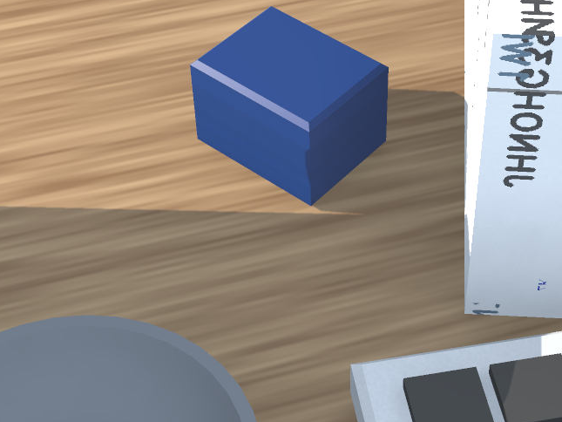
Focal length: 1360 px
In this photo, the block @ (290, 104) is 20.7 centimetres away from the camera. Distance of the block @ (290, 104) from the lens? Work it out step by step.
Distance = 20.7 cm (given)
No estimate is needed, so the answer is 20.7 cm.
